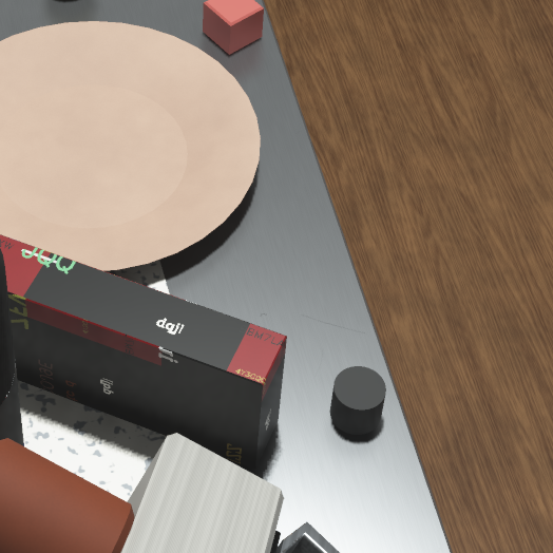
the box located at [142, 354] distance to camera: 93.9 cm
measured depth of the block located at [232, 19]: 119.6 cm
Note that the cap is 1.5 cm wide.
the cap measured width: 1.5 cm
